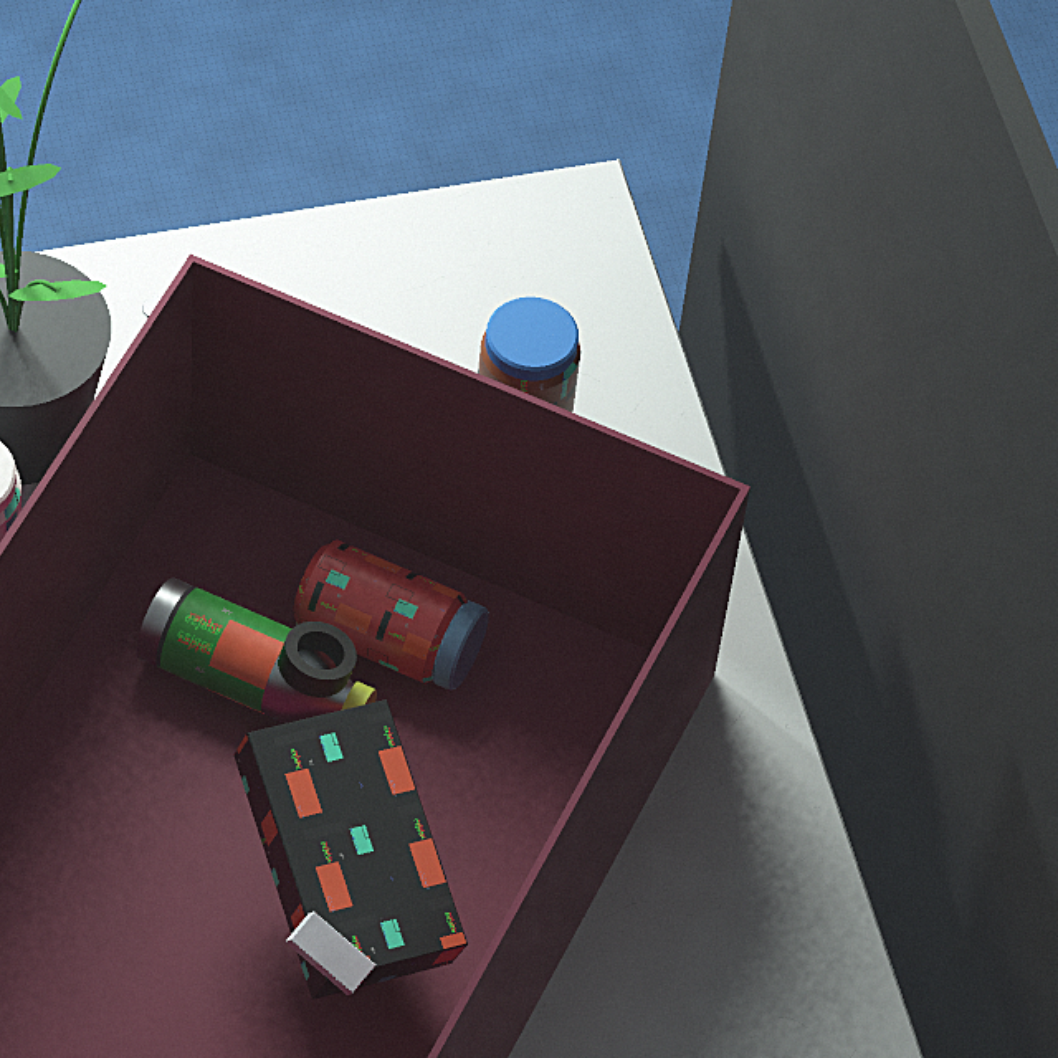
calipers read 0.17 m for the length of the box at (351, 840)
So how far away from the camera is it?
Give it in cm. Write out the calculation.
Physical size = 17.0 cm (given)
Edge pixels: (306, 720), (392, 977)
Size in the image = sqrt((392 - 306)**2 + (977 - 720)**2) = 271 px
Focal length ~ 4720 px
Depth = focal length * physical size / size in the image = 4720 * 17.0 / 271 = 296.1 cm
